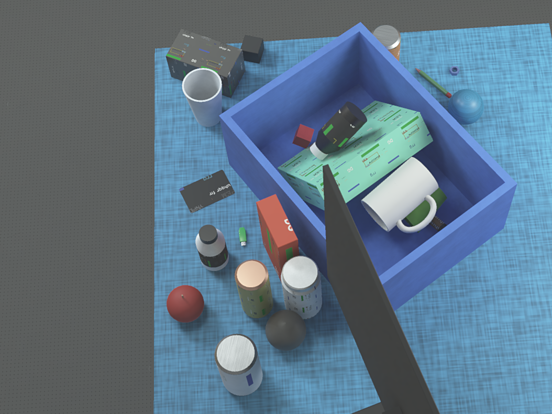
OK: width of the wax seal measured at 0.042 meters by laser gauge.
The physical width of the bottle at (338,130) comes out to 0.05 meters.
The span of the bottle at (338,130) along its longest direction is 0.11 meters.
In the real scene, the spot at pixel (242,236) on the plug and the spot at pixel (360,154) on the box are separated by 0.26 meters, point to point.
